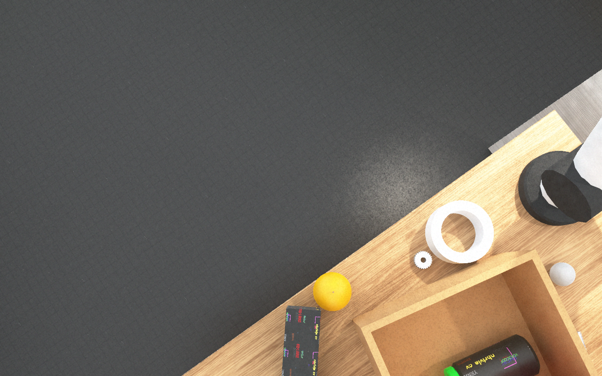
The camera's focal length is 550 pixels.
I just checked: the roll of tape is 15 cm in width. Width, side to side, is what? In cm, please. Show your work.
Actual span ≈ 15.0 cm (given)
There's nothing to calculate: the width is 15.0 cm.
